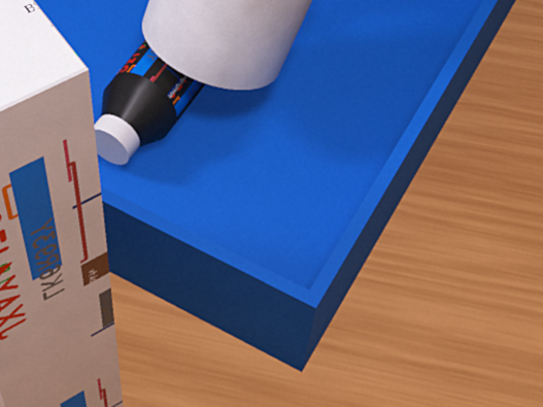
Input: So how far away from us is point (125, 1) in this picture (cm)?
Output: About 75.5 cm
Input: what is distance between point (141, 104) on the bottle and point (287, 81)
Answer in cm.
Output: About 12 cm
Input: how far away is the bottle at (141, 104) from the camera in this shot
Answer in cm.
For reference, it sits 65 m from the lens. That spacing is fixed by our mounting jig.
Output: That 65 m doesn't fit this picture. I'd estimate 64.7 cm.
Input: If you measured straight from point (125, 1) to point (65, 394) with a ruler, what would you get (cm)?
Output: About 36.2 cm
